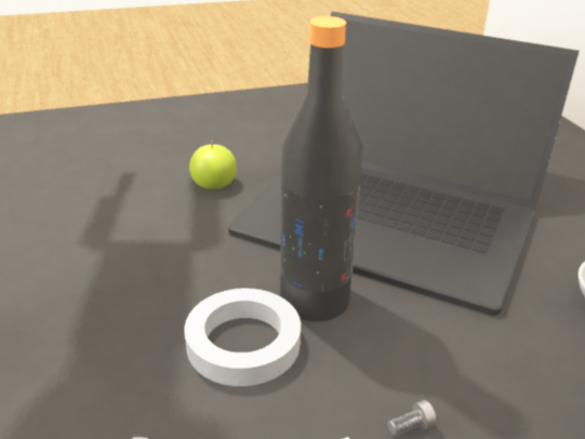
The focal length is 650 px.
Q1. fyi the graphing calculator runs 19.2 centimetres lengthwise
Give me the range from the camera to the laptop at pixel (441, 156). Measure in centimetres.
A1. 89

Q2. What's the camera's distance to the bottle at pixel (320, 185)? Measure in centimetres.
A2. 59.1

